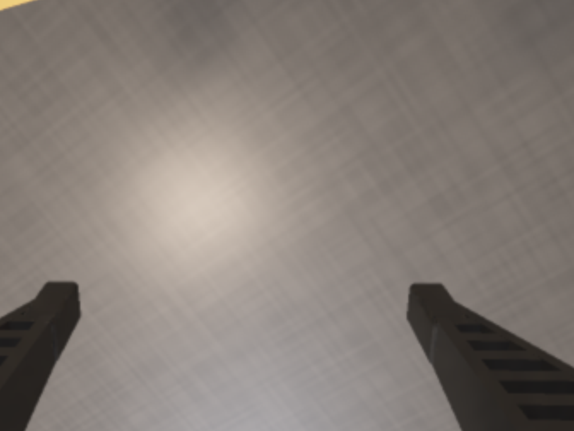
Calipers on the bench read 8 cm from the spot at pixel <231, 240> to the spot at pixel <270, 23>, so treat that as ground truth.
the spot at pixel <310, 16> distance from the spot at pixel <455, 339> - 13 cm
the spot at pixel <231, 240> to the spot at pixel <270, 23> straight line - 8 cm
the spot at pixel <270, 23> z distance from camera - 21 cm
